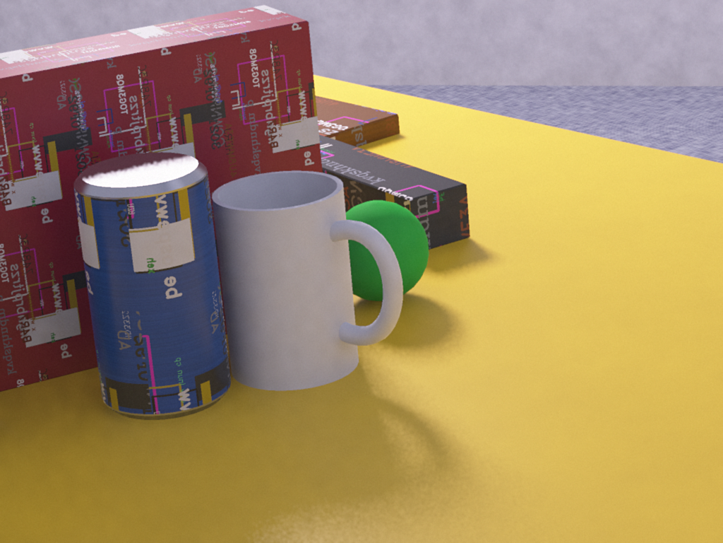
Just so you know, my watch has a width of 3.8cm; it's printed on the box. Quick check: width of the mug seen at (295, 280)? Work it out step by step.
Distance from the camera: about 100.3 cm
Opposite edges: (222, 288), (399, 268)
Size in pixels = sqrt((399 - 222)^2 + (288 - 268)^2) = 178 px
Focal length: about 1990 px
True size = distance from the camera * size in pixels / focal length = 100.3 * 178 / 1990 = 9.0 cm
